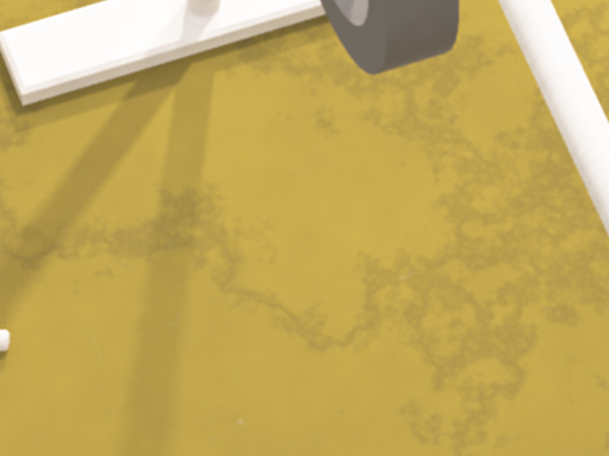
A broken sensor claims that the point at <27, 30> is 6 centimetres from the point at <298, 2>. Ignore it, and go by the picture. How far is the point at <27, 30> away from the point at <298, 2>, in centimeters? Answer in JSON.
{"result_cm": 11}

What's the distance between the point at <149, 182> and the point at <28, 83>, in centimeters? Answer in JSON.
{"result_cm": 6}

